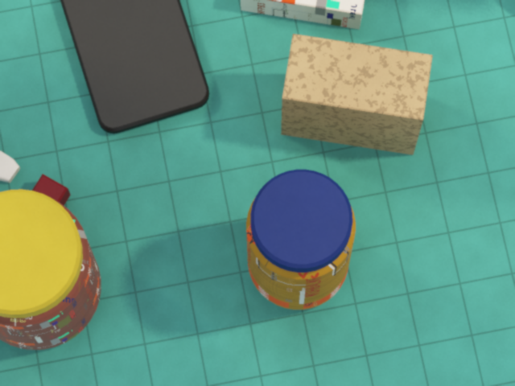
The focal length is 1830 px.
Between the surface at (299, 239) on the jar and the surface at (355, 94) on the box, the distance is 4.3 inches.
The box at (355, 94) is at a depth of 42.6 inches.
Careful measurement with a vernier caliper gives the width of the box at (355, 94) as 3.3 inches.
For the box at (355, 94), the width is 3.3 inches.
